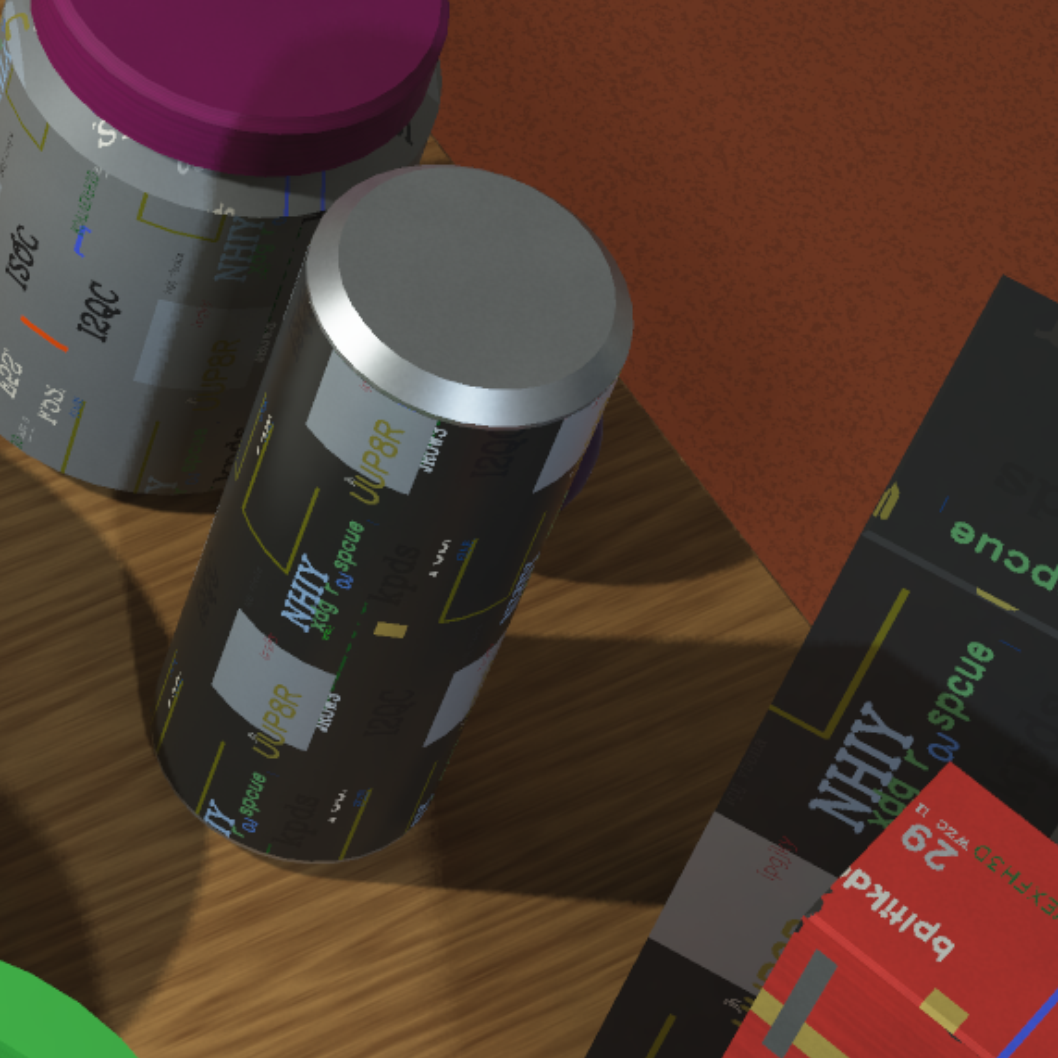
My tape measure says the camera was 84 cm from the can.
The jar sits 90 cm from the camera.
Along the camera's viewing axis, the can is 84 cm out.
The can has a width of 6 cm.
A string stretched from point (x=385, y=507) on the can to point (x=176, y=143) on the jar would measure 10 cm.
